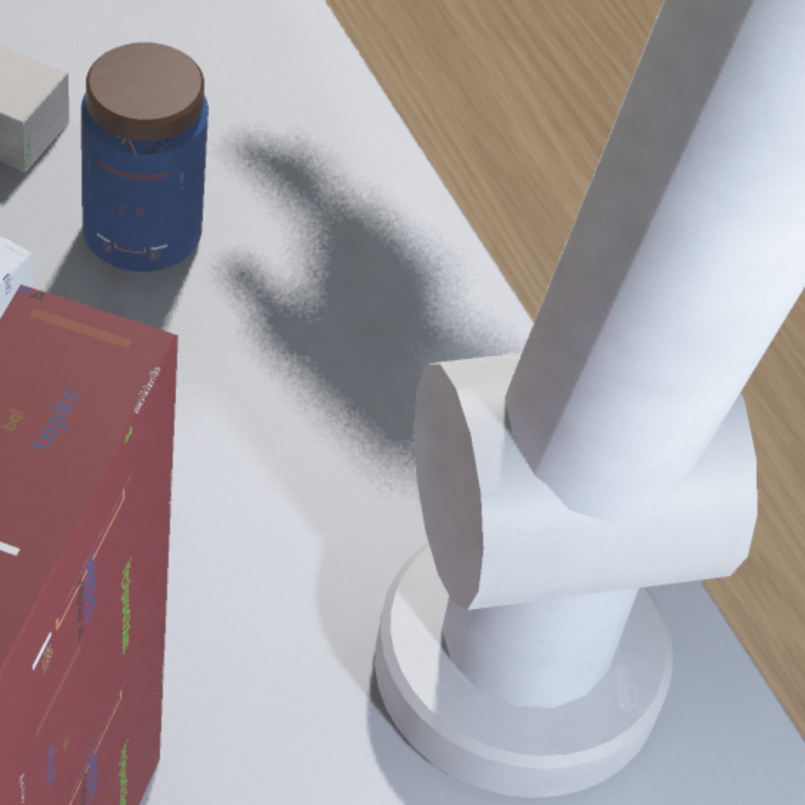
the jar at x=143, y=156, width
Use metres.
Approx. 0.063 meters

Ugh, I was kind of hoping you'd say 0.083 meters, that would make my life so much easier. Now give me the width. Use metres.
Approx. 0.063 meters

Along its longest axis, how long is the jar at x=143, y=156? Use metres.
Approx. 0.122 meters

